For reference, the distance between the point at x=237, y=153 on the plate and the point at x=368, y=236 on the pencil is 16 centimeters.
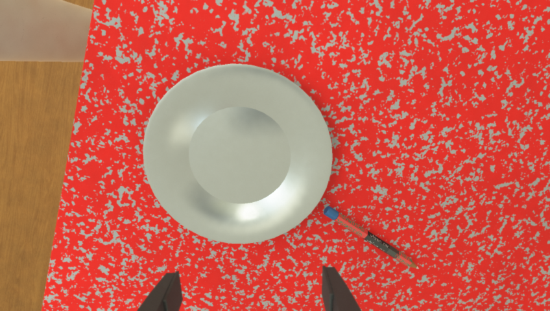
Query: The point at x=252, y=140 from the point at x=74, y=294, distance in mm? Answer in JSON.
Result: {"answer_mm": 265}
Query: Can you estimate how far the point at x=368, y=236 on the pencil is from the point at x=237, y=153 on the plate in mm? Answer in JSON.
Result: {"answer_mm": 160}
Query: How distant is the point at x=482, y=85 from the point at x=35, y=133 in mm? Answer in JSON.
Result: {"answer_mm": 1056}
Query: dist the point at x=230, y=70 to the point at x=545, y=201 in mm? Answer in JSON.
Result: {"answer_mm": 350}
